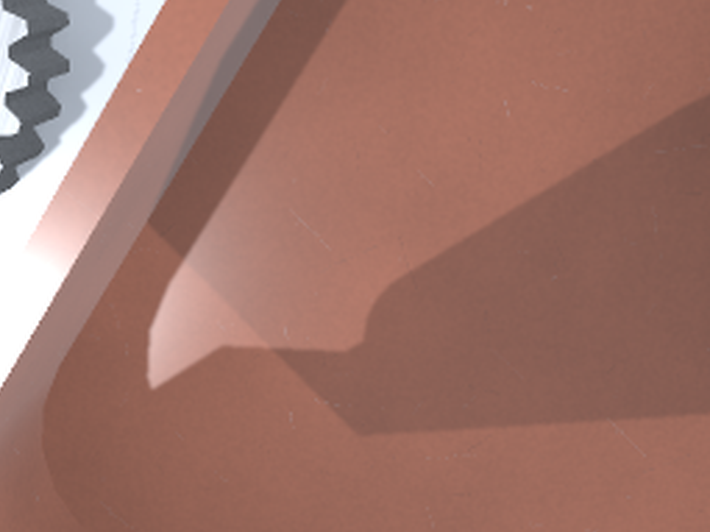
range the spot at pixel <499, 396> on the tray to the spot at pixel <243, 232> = 40 millimetres.
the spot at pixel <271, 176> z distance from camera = 158 millimetres.
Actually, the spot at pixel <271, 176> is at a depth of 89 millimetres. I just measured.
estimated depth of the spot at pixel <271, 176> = 89 millimetres.
